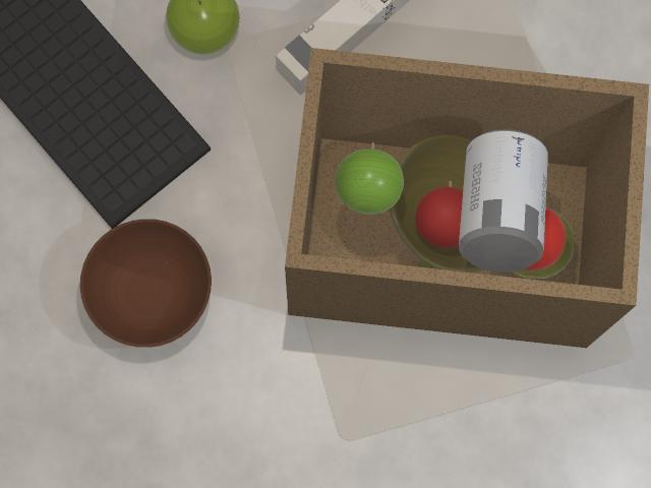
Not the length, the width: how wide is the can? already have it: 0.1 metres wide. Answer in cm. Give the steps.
Actual size ≈ 10.0 cm, as given
There's nothing to calculate: the width is 10.0 cm.
